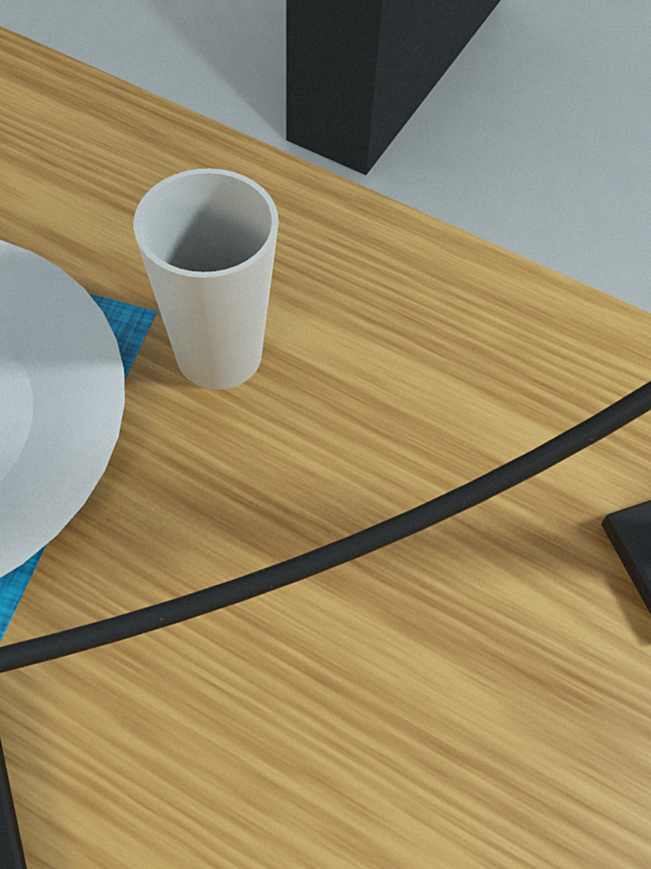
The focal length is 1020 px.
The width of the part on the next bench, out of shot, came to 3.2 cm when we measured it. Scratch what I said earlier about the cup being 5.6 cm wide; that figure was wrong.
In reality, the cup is 6 cm wide.
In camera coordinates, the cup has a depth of 51.5 cm.
